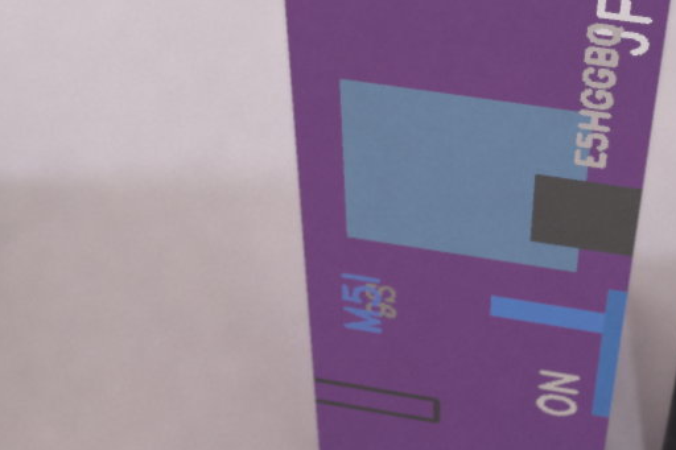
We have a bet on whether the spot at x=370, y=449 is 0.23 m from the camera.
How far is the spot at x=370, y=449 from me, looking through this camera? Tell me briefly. Roughly 0.201 m from the viewpoint.
